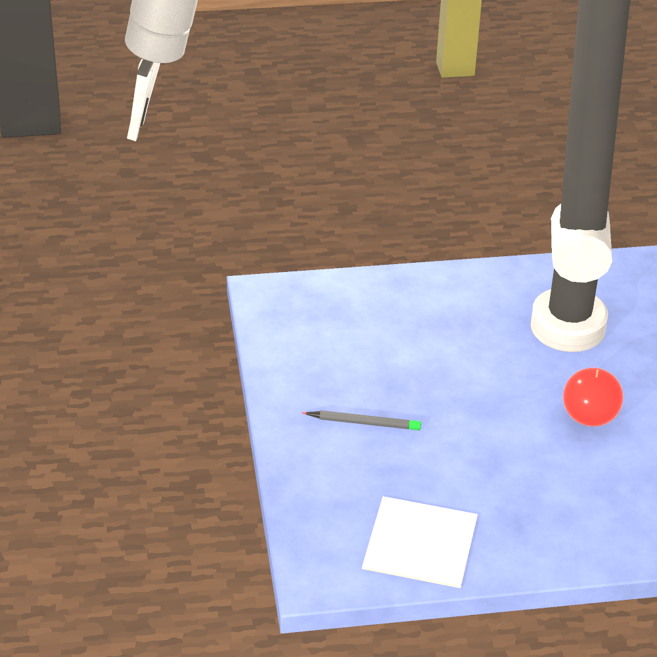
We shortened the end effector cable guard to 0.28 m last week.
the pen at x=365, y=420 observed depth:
2.05 m
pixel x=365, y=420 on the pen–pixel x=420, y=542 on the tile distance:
0.2 m
